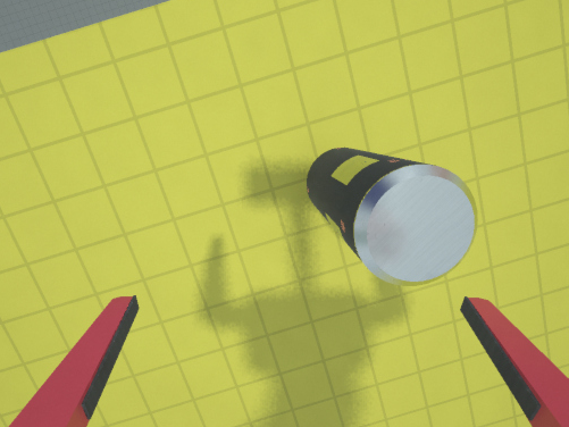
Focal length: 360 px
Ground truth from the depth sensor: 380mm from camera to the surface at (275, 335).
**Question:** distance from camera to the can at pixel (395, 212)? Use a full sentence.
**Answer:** The can at pixel (395, 212) sits 182mm from the camera.

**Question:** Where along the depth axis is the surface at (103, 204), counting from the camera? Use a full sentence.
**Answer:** Along the camera's viewing axis, the surface at (103, 204) is 330mm out.

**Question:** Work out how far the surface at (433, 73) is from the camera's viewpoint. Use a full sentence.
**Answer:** Along the camera's viewing axis, the surface at (433, 73) is 332mm out.

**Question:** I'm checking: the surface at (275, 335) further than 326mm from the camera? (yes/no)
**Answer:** yes

